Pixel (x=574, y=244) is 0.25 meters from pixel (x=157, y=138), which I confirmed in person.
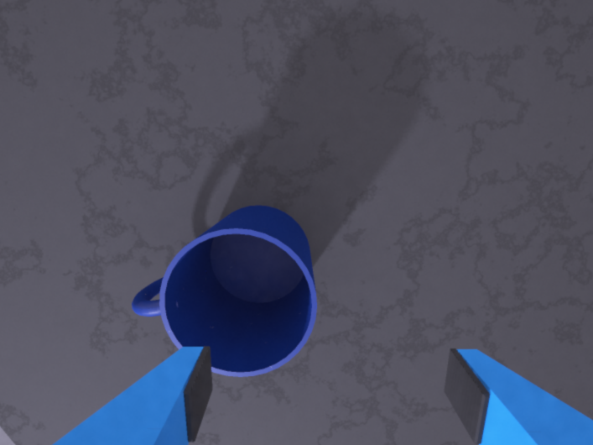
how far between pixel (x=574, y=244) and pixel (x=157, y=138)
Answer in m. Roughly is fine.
0.25 meters
